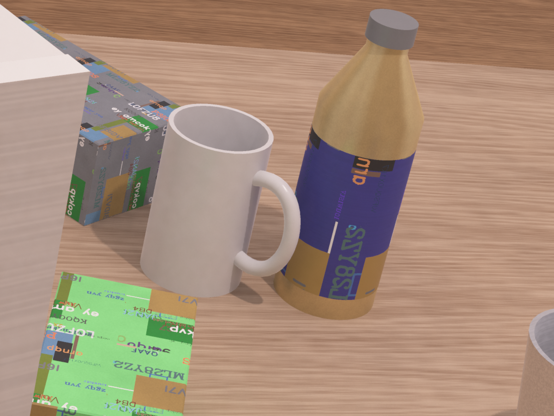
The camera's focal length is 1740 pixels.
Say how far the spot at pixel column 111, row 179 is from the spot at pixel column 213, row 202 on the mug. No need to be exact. 11 centimetres.
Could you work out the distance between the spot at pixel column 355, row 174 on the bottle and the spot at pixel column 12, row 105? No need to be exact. 49 centimetres.
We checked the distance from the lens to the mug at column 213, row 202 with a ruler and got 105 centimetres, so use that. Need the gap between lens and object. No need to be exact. 105 centimetres.
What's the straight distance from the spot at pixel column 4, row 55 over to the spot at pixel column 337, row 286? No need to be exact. 52 centimetres.
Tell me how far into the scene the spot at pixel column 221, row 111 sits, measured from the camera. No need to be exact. 109 centimetres.
